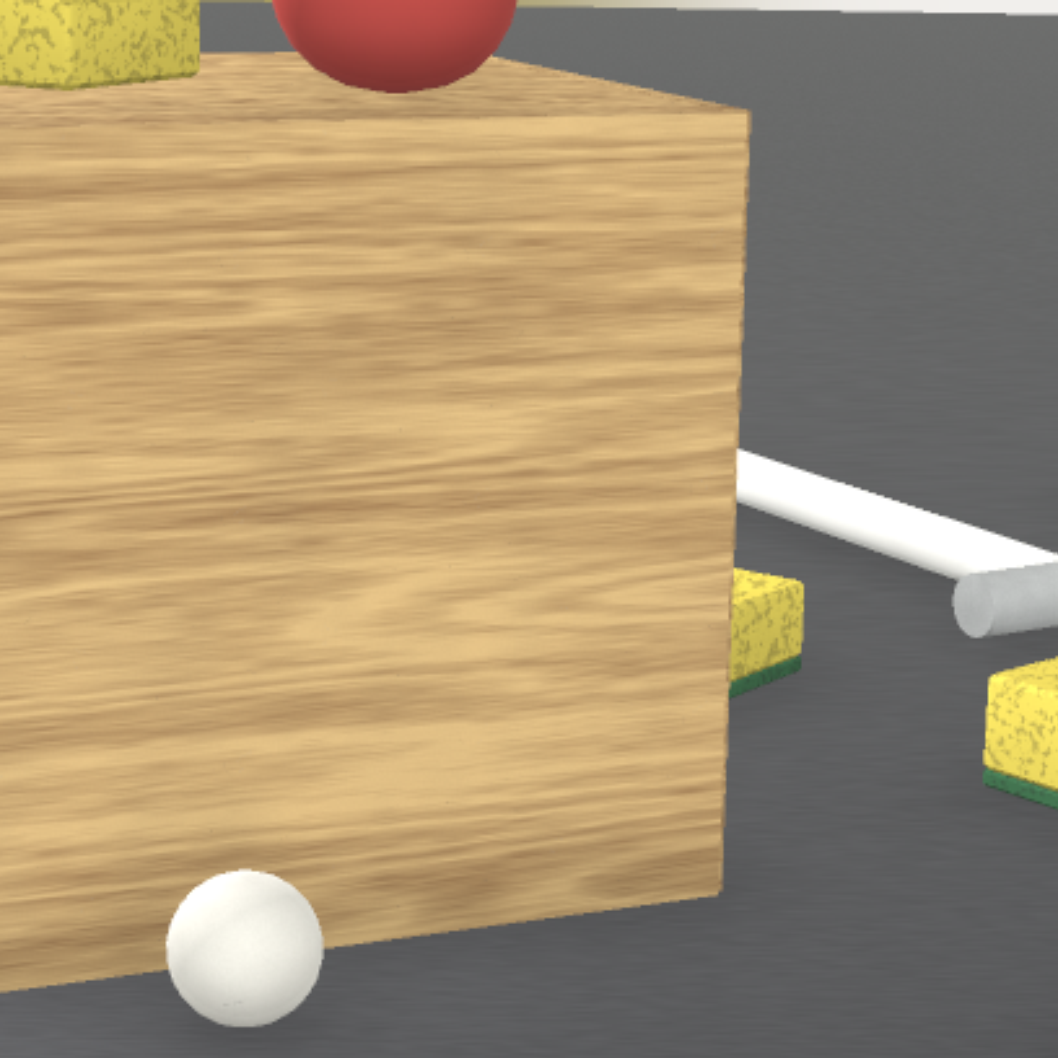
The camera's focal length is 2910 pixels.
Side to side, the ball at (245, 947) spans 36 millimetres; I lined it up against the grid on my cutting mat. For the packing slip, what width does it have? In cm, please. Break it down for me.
Physical span ~ 3.6 cm (as stated)
Answer: 3.6 cm
